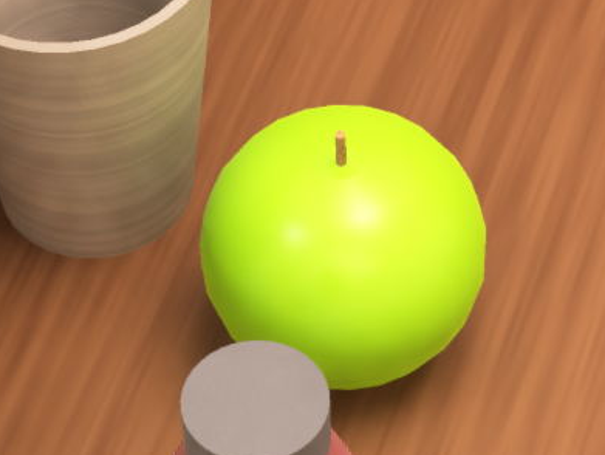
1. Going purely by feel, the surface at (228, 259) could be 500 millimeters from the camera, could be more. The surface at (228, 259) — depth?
Close to 680 millimeters.
